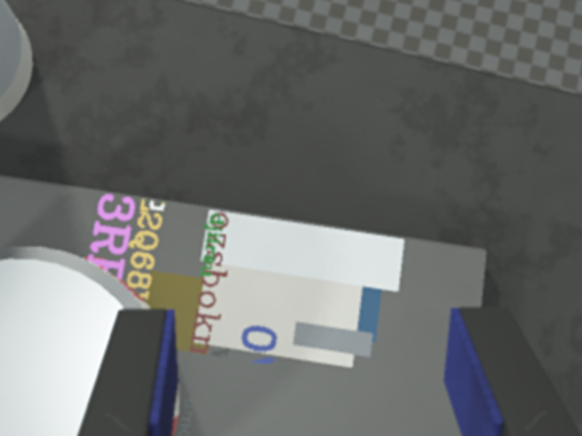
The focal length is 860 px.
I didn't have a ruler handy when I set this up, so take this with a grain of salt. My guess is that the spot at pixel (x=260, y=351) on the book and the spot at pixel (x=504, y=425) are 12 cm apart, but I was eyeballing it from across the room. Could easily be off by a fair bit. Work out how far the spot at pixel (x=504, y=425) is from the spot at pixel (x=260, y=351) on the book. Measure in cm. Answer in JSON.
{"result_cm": 14.8}
